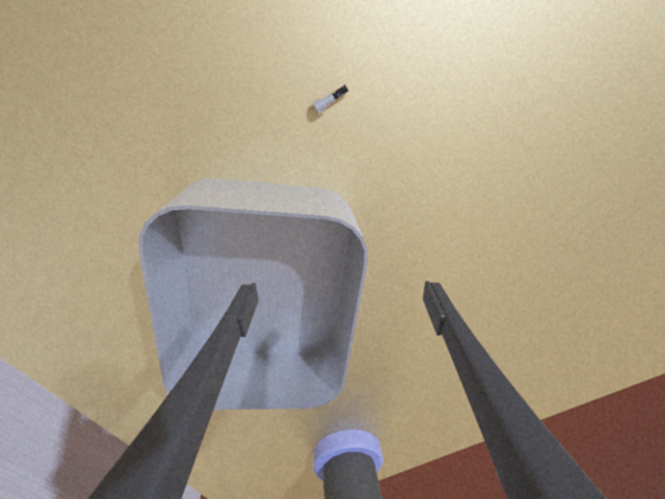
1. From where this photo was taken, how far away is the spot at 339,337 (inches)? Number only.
10.9
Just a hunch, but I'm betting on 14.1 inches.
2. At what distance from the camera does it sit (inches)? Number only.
10.9
